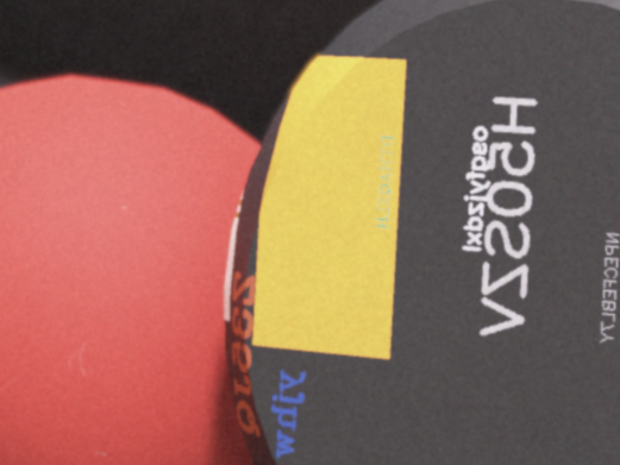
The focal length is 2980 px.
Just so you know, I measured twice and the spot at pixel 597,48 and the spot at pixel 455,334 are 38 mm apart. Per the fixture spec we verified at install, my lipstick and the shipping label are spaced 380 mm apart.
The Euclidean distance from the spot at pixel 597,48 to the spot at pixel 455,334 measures 38 mm.
